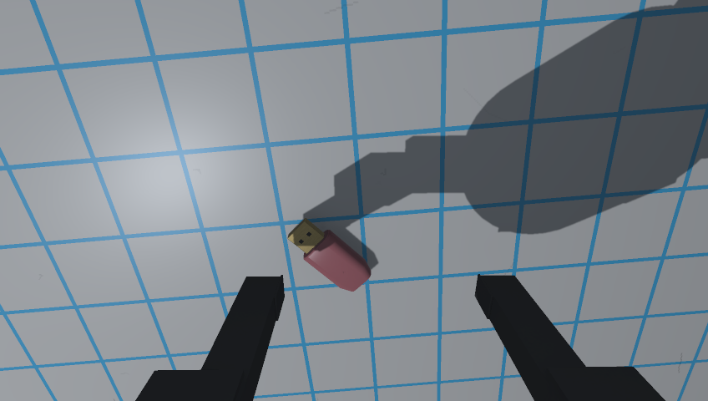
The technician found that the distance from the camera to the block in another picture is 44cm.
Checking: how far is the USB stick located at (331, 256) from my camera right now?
16.2cm
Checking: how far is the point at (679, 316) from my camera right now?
19.4cm
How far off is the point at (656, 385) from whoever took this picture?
21.5cm
